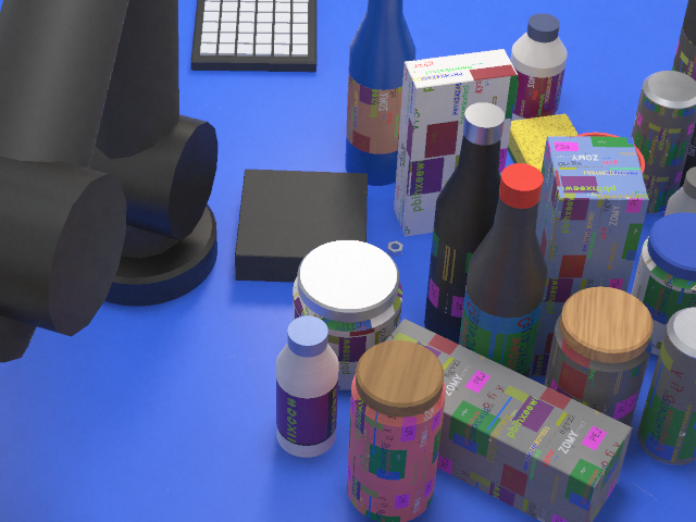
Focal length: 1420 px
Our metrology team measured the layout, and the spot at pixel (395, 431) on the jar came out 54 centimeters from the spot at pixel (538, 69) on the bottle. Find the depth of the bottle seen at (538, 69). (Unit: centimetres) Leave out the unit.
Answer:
146.5
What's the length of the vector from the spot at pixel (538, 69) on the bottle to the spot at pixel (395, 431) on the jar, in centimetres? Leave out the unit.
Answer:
54
